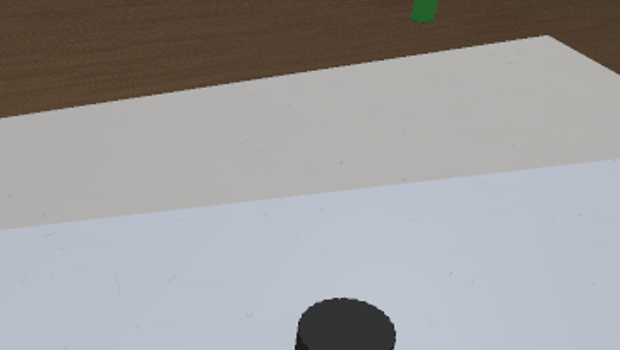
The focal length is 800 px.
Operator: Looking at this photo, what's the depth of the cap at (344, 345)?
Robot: About 23.5 centimeters.
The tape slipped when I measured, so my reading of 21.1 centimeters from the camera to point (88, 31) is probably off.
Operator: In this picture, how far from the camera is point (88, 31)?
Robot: About 231.4 centimeters.
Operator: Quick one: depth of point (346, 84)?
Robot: About 41.4 centimeters.
